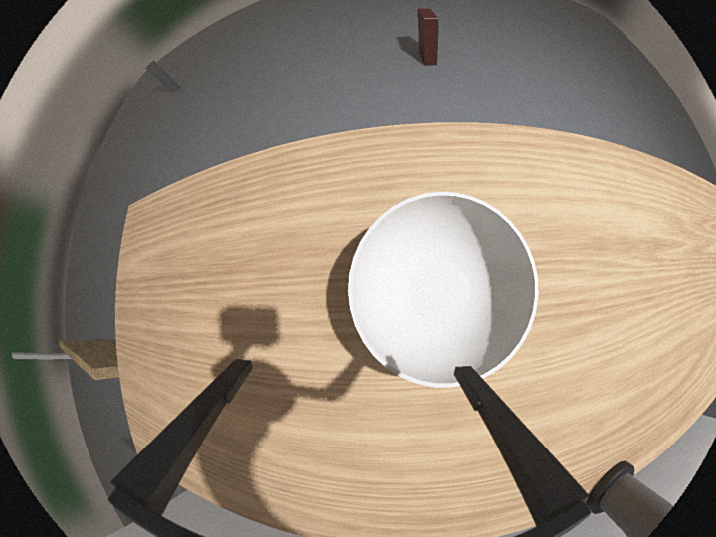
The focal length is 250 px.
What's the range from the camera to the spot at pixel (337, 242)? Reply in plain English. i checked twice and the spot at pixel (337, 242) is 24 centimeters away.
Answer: 24 centimeters, as you mentioned.
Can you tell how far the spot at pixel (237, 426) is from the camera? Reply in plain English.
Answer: That's 22.7 centimeters.
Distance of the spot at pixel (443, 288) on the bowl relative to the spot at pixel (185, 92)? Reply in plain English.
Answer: I get 281.5 centimeters.
